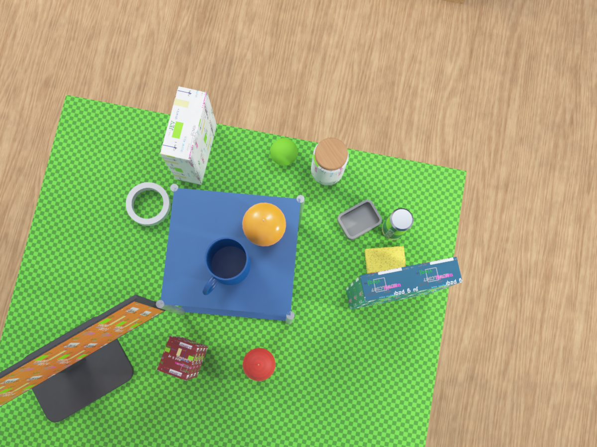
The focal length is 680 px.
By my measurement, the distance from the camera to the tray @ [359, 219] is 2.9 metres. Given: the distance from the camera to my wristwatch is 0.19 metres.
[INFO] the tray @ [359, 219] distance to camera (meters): 2.9
